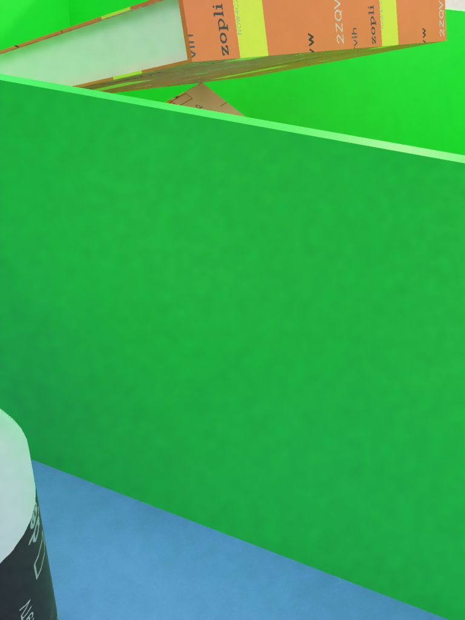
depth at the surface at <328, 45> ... 260 mm
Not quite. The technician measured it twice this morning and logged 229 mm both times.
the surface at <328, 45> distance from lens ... 229 mm
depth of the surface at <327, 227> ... 151 mm
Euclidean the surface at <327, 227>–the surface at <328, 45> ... 111 mm
